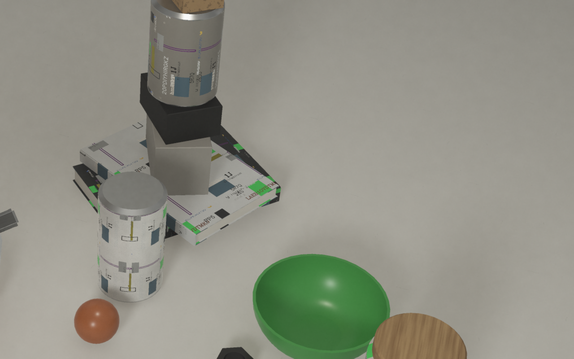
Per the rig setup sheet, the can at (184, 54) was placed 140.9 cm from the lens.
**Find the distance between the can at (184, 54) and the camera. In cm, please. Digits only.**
140.9

